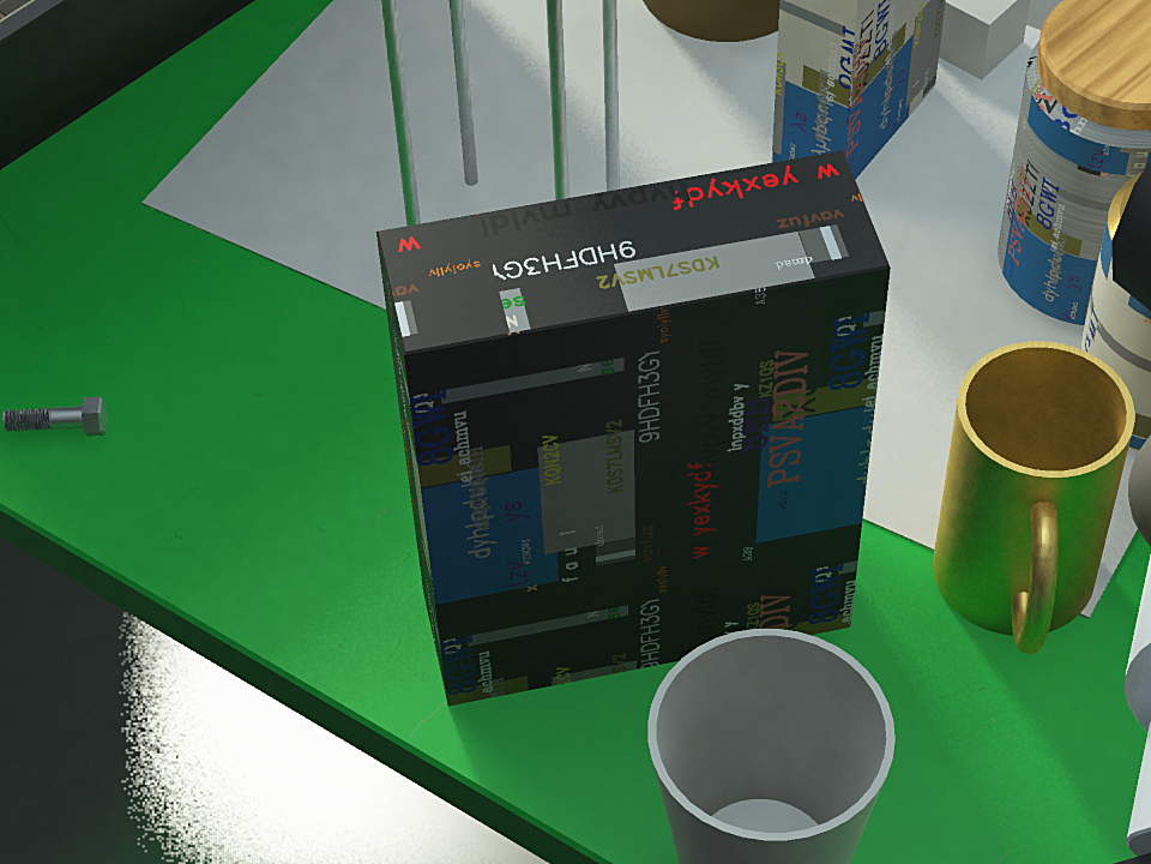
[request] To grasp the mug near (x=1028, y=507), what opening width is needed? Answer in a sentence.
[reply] The mug near (x=1028, y=507) has a width of 0.064 m.
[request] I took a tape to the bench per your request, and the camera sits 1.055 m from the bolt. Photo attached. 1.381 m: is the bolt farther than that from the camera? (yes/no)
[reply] No
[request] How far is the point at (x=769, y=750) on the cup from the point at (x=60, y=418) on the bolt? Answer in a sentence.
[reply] The segment joining the point at (x=769, y=750) on the cup and the point at (x=60, y=418) on the bolt has a length of 0.35 m.
